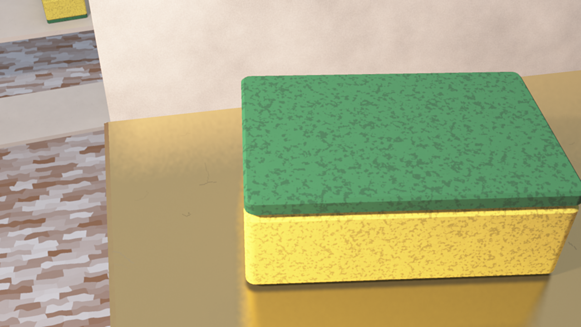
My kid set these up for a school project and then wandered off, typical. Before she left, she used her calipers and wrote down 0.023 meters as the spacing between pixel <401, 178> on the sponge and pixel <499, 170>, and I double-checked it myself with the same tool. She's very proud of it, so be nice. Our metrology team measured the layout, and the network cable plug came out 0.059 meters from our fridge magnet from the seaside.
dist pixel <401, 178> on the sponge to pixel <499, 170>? 0.023 meters.
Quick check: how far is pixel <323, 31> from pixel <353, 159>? 0.207 meters.
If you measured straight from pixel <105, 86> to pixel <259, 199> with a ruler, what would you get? 0.222 meters.
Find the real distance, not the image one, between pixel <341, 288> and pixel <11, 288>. 0.677 meters.
